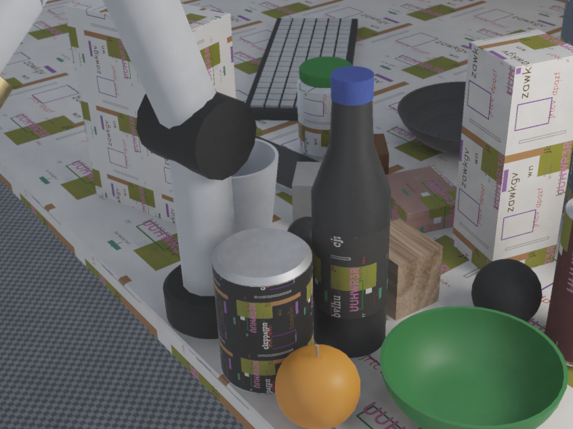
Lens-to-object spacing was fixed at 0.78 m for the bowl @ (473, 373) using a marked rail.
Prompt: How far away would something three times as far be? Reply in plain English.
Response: Going by the figure you gave, it's 2.34 m.

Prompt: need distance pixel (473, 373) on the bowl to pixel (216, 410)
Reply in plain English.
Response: Measured in 3D, the distance from pixel (473, 373) on the bowl to pixel (216, 410) is 1.11 m.

